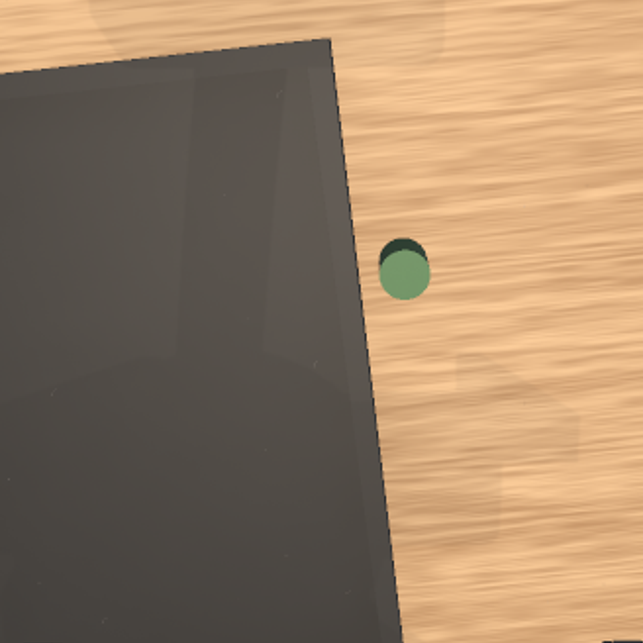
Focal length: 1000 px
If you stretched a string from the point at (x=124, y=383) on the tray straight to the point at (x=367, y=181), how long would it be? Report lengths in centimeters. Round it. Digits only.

12

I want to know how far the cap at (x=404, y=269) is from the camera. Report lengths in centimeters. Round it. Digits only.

34

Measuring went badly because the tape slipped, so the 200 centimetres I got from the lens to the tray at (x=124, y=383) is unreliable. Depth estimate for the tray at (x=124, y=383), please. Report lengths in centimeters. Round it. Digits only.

37

